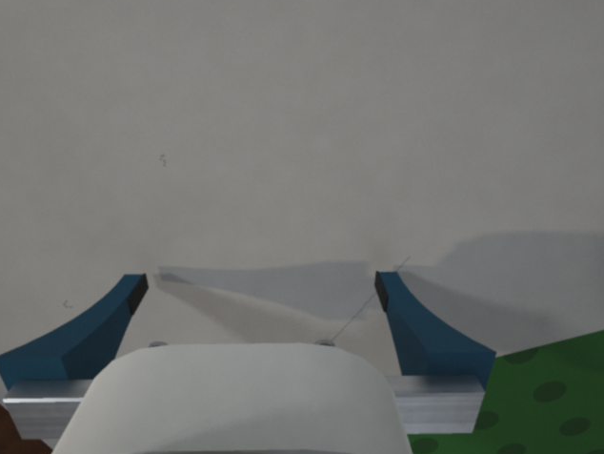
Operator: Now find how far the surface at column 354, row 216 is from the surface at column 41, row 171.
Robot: 0.104m
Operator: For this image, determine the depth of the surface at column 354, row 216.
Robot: 0.132m
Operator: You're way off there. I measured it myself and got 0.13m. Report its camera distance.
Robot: 0.13m
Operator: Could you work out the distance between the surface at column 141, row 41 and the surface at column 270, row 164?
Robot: 0.049m
